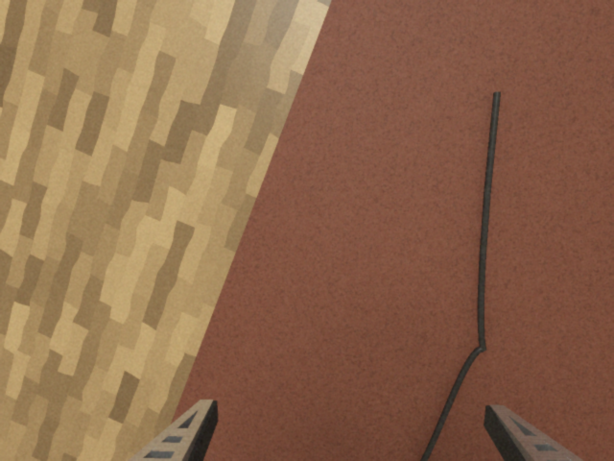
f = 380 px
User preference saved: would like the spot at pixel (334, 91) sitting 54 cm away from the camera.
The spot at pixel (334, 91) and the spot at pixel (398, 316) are 12.9 cm apart.
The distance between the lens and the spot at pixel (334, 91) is 20.1 cm.
